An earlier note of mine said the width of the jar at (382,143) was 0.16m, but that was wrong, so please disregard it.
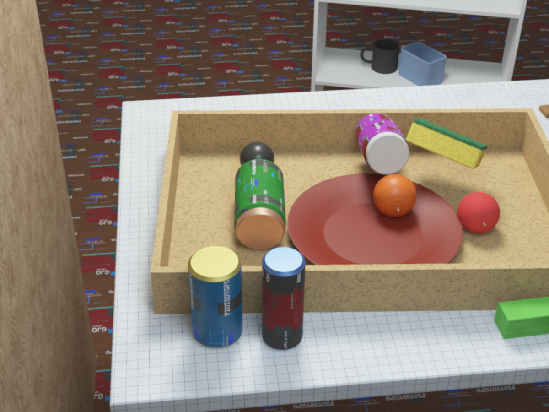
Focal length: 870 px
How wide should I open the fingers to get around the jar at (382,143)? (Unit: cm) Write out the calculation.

Distance from the camera ≈ 131.0 cm
Edges: (361, 154), (401, 133)
Span in the image = √((401 - 361)² + (154 - 133)²) = 45 px
Actual span = distance from the camera · span in the image / focal length = 131.0 · 45 / 870 = 6.8 cm
